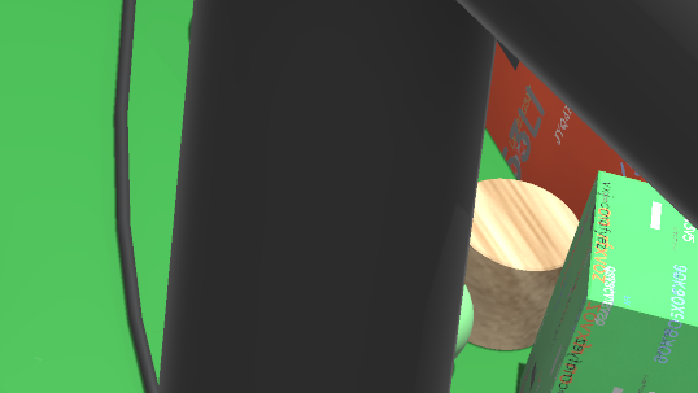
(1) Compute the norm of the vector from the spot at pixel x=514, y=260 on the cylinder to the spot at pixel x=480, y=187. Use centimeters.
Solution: 4 cm
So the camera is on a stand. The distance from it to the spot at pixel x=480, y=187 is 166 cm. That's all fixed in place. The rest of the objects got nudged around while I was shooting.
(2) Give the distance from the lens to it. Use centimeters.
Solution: 166 cm
